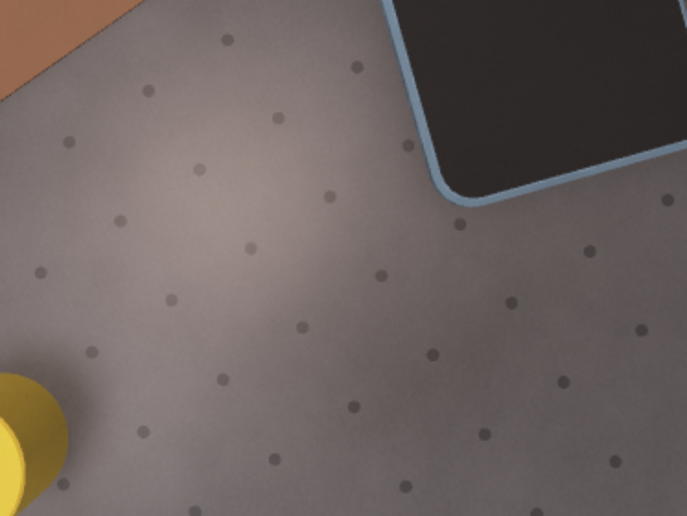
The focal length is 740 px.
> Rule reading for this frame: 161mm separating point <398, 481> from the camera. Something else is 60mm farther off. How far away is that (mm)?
221mm
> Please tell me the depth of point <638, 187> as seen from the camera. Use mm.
Around 157mm
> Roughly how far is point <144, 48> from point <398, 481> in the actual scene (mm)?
Around 107mm
